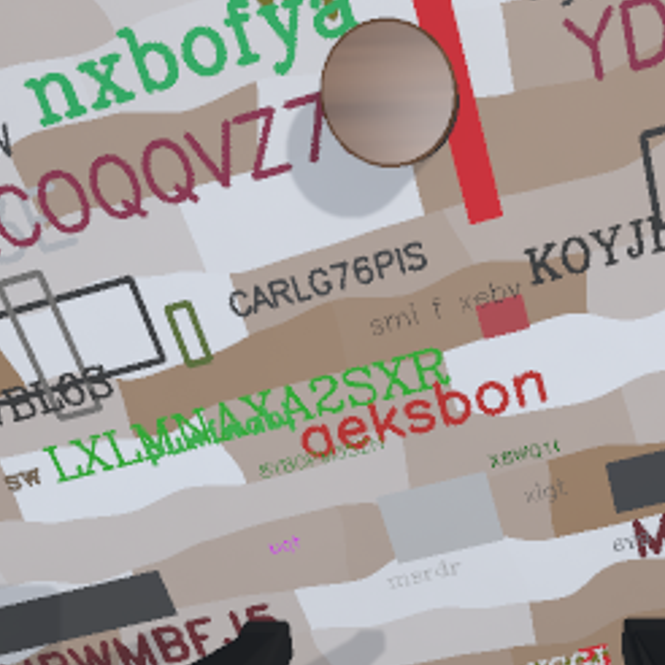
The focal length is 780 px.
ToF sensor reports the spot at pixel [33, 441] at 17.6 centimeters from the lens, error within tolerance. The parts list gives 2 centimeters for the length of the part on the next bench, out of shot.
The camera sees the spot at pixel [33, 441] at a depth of 17.6 centimeters.
